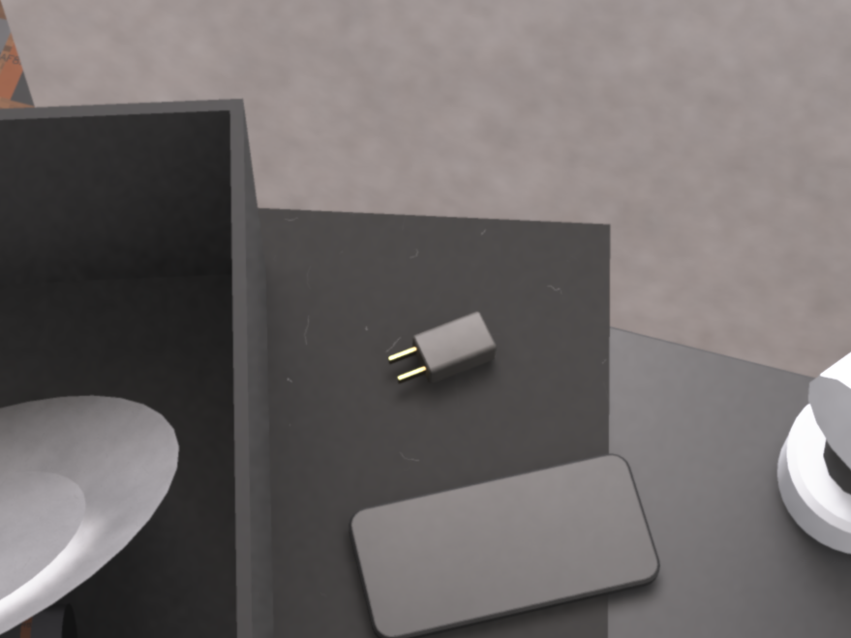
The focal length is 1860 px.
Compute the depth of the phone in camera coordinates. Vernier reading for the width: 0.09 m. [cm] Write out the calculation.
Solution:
Physical size = 9.0 cm (given)
Edges: (489, 480), (519, 614)
Apparent size = √((519 − 489)² + (614 − 480)²) = 137 px
Depth = focal length × physical size / apparent size = 1860 × 9.0 / 137 = 122.2 cm
